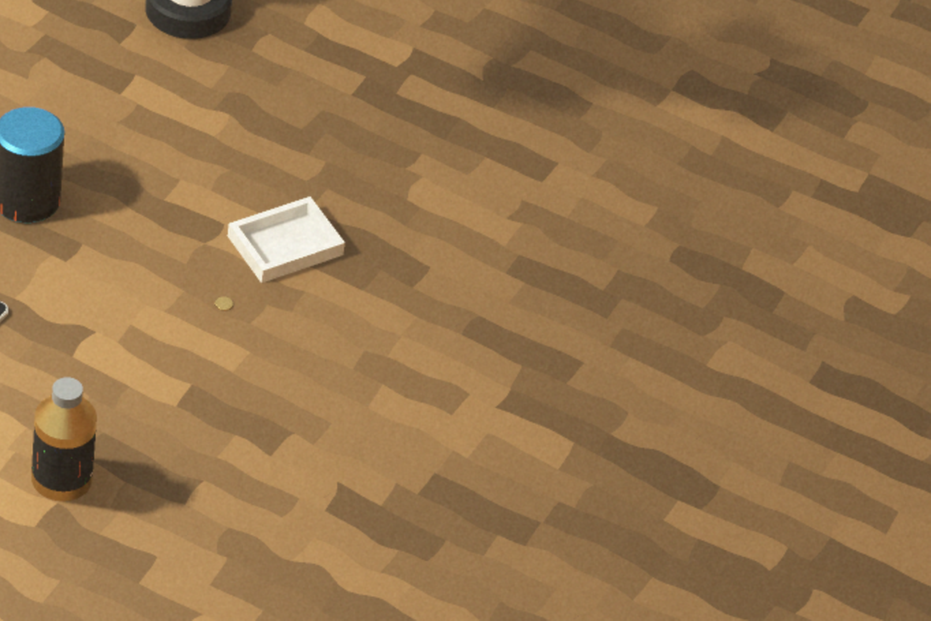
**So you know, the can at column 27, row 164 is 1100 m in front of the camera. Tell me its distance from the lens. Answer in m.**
1100 m can't be right. It looks like about 4.18 m.

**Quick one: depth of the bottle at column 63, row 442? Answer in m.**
3.9 m

